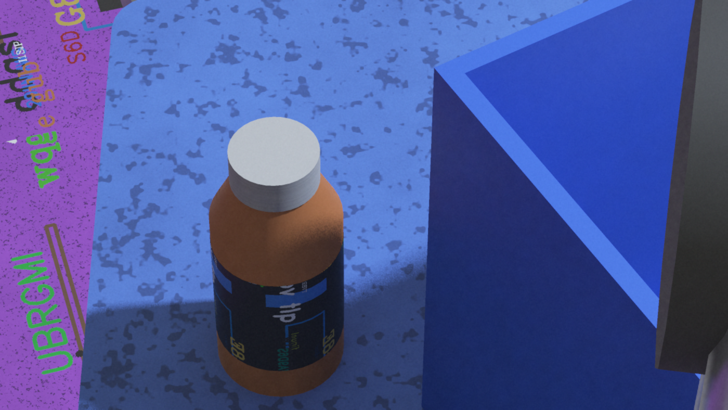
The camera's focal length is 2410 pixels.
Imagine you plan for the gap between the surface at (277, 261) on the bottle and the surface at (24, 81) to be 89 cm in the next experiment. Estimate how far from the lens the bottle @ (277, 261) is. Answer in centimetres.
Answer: 79 cm
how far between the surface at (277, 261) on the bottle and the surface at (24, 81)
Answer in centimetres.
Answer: 128.6 cm
